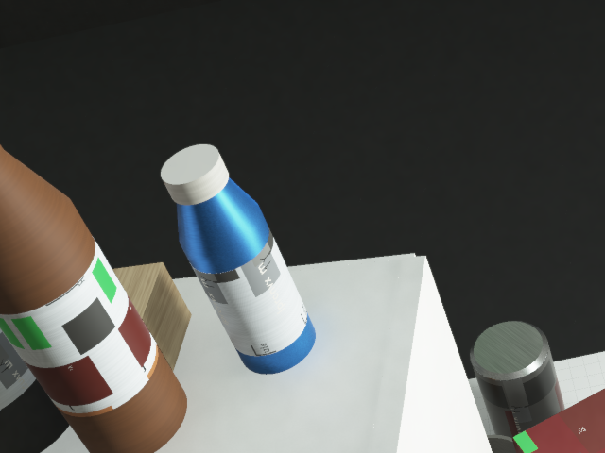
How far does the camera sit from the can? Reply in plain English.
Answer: It's roughly 863 millimetres from the lens.
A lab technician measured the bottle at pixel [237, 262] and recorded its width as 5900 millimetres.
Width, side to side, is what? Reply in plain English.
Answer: I think there's been a mix-up: it looks like 43 millimetres, not 5900 millimetres.
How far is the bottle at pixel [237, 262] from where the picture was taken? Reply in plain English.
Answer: Maybe 517 millimetres.
